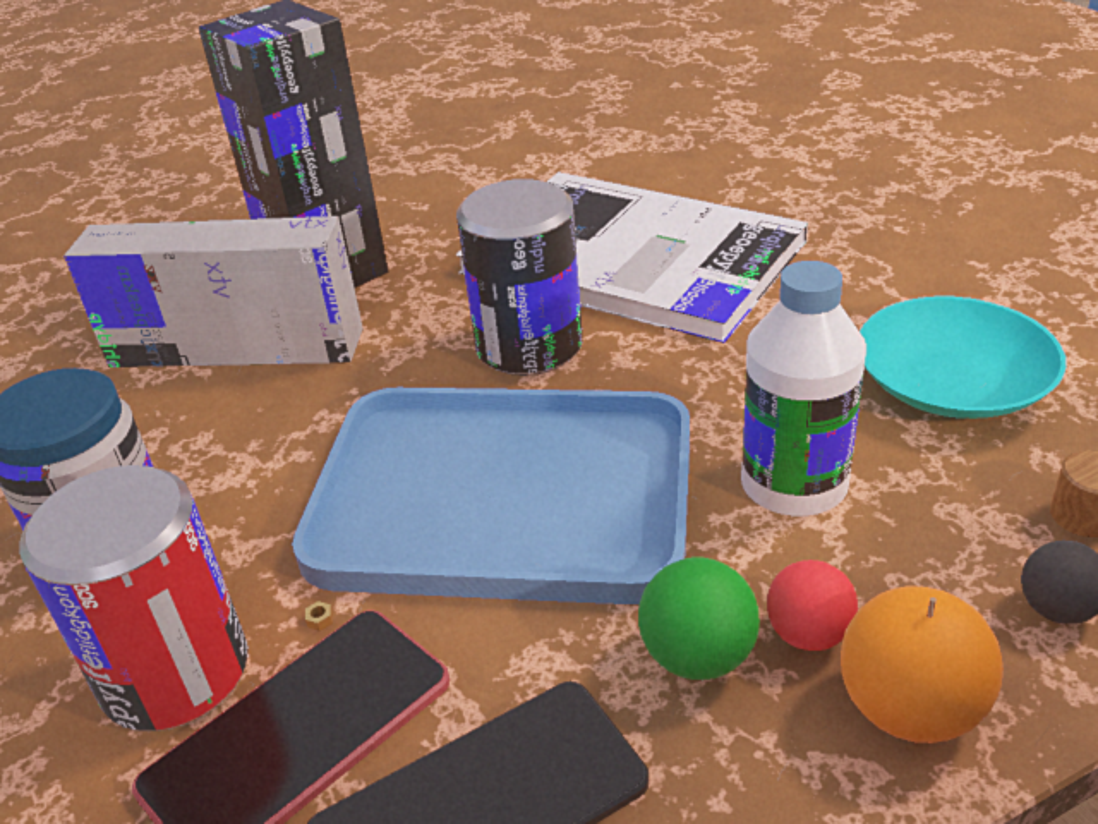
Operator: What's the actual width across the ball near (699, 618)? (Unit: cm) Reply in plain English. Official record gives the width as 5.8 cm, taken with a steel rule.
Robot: 5.8 cm wide.
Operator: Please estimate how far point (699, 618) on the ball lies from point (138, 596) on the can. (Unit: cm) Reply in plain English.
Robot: It comes to 25.9 cm.
